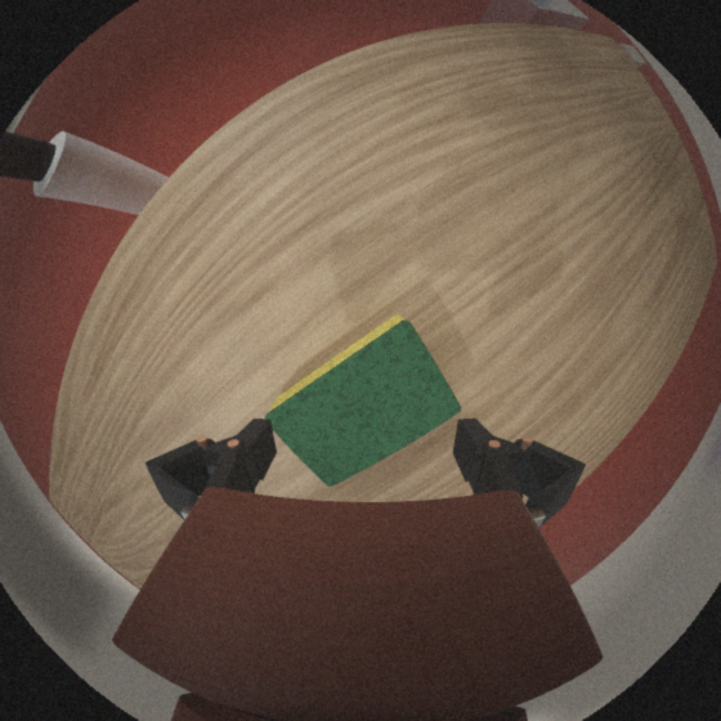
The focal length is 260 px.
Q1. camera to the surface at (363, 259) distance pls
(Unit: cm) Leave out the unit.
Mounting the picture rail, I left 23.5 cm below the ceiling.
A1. 16

